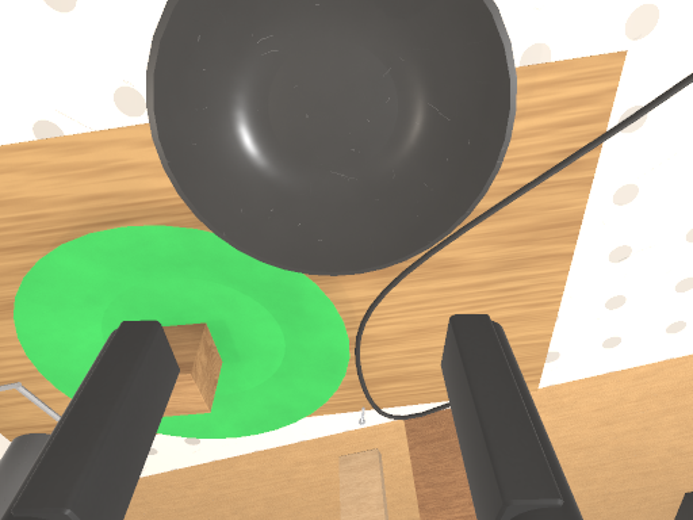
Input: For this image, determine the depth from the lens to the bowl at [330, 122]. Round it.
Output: 23 cm.
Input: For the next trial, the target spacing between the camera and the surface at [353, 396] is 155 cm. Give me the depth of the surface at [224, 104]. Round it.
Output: 21 cm.
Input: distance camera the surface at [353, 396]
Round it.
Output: 40 cm.
